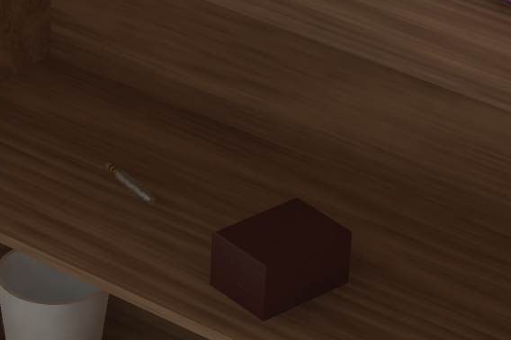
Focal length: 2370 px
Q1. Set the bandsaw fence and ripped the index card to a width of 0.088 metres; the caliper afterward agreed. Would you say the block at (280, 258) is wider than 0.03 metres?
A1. yes

